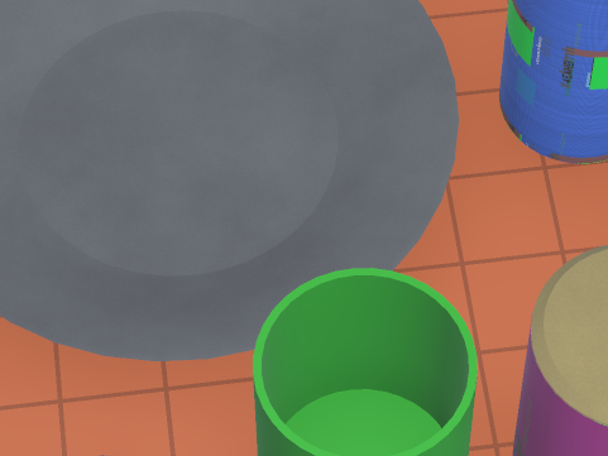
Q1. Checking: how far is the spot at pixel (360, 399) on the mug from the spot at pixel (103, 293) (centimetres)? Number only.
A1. 11

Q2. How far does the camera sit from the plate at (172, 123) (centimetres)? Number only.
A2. 100.3

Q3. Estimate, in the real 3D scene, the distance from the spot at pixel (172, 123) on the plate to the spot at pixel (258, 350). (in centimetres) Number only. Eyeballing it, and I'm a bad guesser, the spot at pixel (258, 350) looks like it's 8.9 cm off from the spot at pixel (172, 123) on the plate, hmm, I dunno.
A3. 18.2

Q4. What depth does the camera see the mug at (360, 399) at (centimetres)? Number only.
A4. 93.5

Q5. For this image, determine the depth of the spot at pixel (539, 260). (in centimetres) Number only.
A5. 97.1

